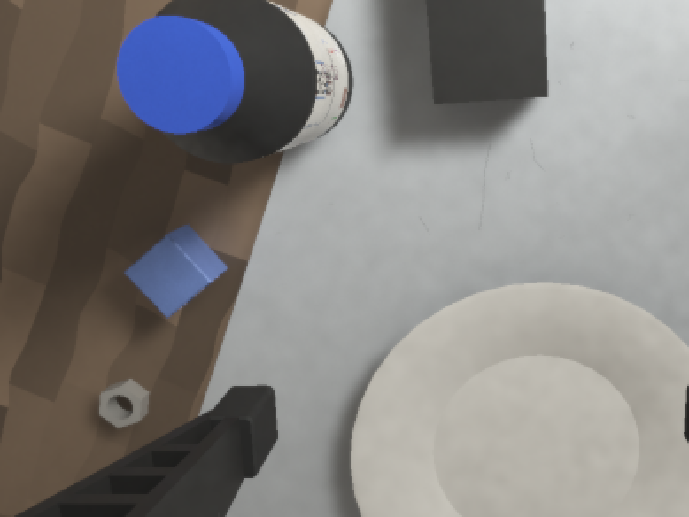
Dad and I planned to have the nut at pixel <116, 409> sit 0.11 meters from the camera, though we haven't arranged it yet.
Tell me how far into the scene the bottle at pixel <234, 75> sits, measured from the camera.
Around 0.223 meters

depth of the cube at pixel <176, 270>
Around 0.362 meters

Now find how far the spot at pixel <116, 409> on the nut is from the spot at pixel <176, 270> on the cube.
Around 0.089 meters

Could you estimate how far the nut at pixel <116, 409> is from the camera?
Around 0.406 meters

